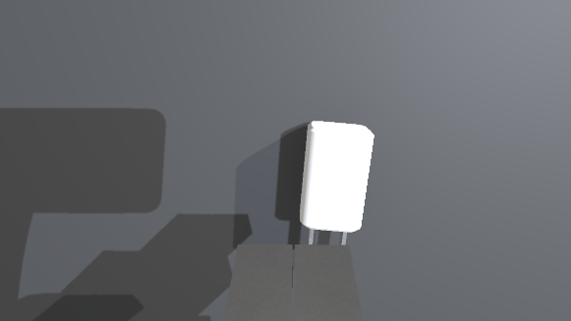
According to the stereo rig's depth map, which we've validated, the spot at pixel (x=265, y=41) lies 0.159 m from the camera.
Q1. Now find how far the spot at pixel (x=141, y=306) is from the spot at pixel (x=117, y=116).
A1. Straight line: 0.107 m.

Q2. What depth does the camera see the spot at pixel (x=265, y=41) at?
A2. The depth is 0.159 m.

